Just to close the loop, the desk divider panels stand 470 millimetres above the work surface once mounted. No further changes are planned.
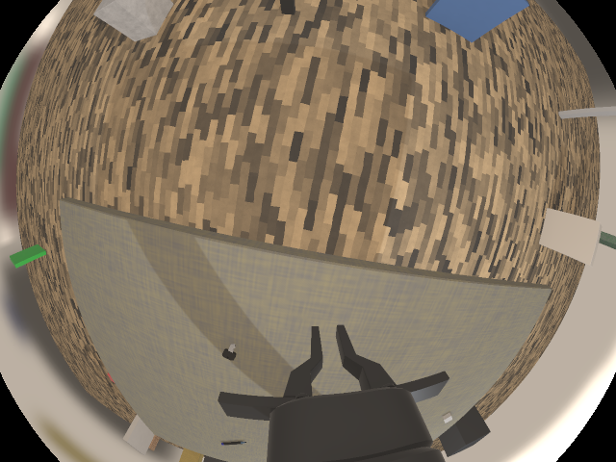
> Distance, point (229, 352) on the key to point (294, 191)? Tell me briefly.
About 755 millimetres, straight-line.
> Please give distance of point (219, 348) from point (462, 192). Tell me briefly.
Around 1249 millimetres.
